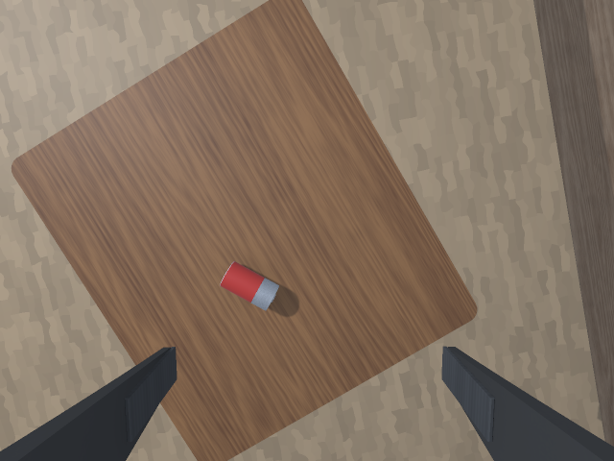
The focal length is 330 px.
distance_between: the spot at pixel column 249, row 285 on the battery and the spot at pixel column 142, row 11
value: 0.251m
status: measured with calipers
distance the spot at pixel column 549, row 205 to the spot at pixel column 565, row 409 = 0.189m.
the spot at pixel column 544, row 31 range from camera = 0.86m.
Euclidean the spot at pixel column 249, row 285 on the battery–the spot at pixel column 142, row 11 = 0.251m.
